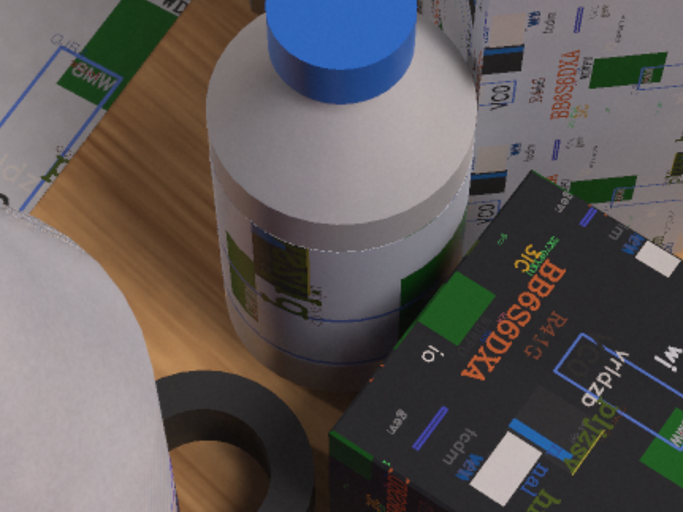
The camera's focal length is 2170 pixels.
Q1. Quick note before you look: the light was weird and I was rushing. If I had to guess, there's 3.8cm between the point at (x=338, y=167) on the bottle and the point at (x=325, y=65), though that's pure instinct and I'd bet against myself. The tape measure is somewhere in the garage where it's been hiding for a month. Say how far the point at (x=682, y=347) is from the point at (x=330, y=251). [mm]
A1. roughly 77 mm

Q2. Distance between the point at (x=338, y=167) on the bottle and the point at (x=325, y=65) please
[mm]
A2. roughly 28 mm

